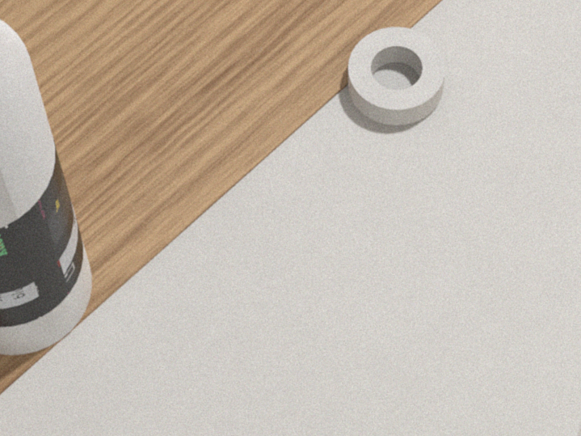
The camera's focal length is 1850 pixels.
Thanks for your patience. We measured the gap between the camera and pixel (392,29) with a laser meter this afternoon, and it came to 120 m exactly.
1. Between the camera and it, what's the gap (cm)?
Roughly 115.1 centimeters. The 120 m figure must have the wrong number or unit.
